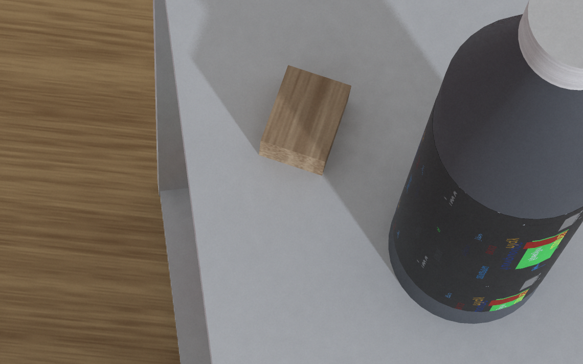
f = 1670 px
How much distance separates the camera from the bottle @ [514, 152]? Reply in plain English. Looks like 464 mm.
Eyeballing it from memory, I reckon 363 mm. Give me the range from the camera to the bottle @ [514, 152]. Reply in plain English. It's 464 mm away.
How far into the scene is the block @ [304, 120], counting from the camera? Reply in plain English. 603 mm or so.
